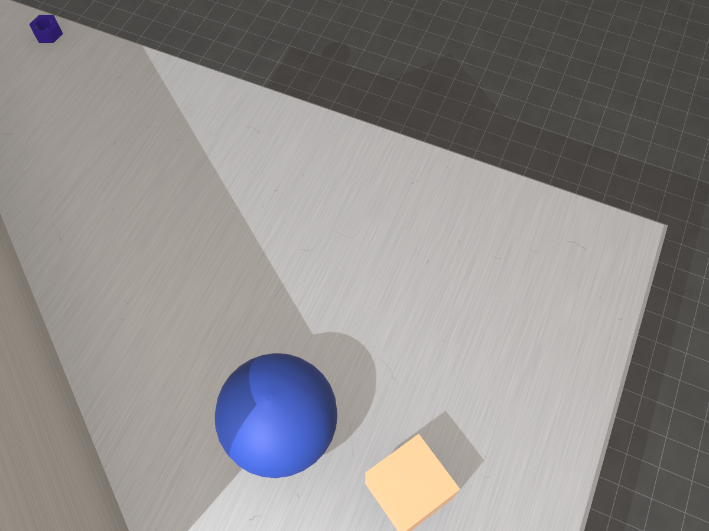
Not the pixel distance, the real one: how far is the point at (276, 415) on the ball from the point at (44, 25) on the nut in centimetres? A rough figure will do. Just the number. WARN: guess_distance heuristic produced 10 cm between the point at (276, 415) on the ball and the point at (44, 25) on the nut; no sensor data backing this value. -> 25
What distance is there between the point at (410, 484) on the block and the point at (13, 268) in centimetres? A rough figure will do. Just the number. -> 18
